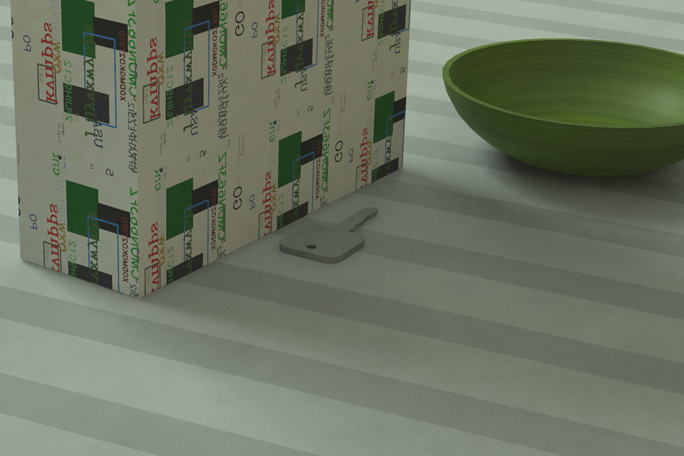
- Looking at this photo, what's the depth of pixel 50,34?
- 615 mm
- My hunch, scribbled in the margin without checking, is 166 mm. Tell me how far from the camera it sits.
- 615 mm
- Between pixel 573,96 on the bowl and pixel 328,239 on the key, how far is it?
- 206 mm
